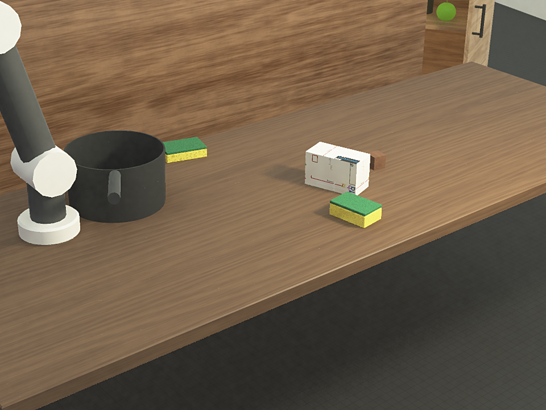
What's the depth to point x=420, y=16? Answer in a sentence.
Its depth is about 3.01 metres.
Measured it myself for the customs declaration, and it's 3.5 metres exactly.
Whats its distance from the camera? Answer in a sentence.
No need to estimate: it's 3.5 metres.
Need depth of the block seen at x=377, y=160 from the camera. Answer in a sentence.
The depth is 2.58 metres.
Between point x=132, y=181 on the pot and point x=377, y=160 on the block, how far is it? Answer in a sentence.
I get 0.66 metres.
